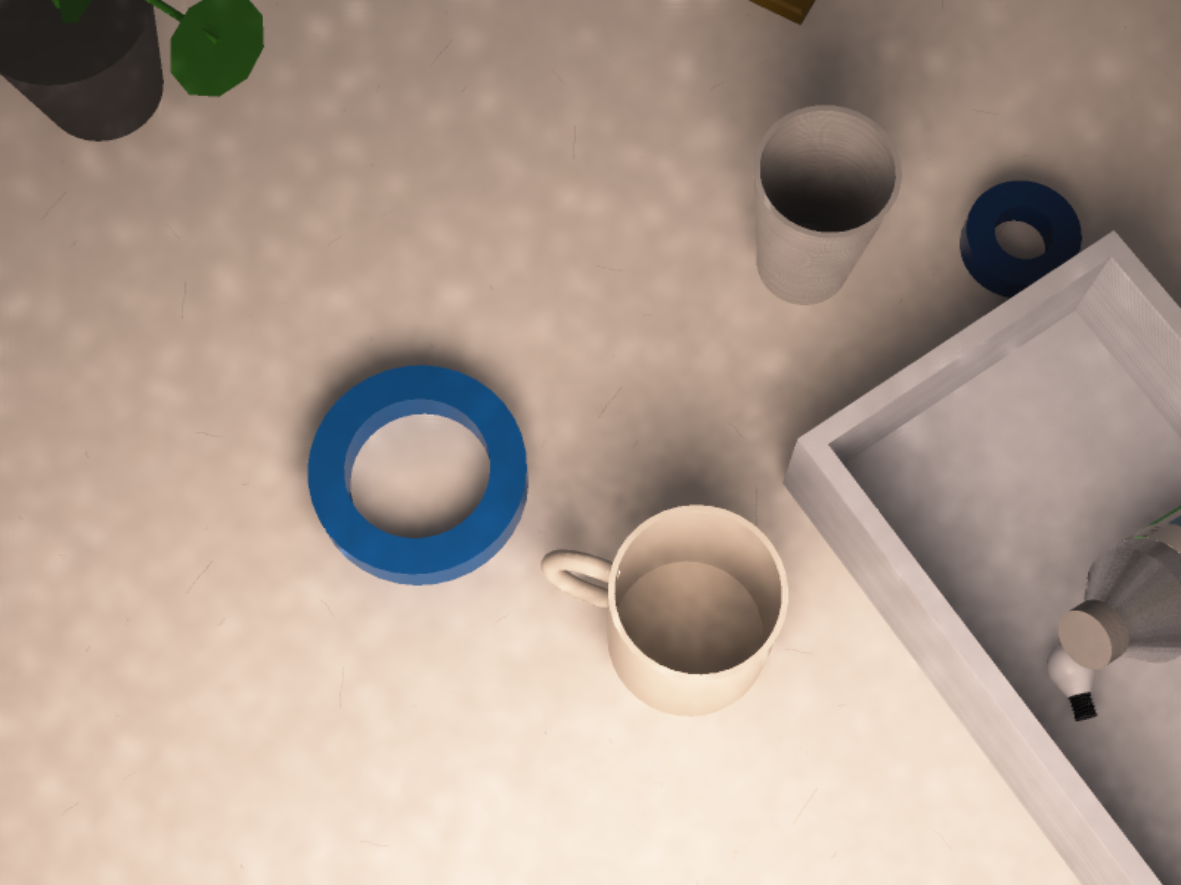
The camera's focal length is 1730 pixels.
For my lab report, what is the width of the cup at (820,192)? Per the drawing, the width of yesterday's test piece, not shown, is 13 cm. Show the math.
Depth ≈ 86.2 cm
Edge pixels: (755, 205), (892, 205)
Apparent span = 892 - 755 = 137 px
Physical span = depth · apparent span / focal length = 86.2 · 137 / 1730 = 6.8 cm
